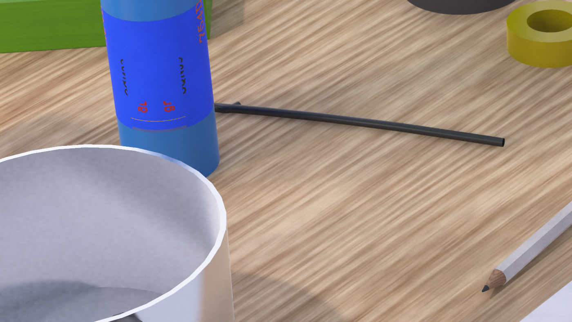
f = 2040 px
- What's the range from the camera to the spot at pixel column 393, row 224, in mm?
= 1186
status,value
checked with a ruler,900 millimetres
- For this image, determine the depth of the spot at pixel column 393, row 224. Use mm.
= 900
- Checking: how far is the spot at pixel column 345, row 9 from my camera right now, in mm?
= 1075
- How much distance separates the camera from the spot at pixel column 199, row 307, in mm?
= 759
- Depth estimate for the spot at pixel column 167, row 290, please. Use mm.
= 860
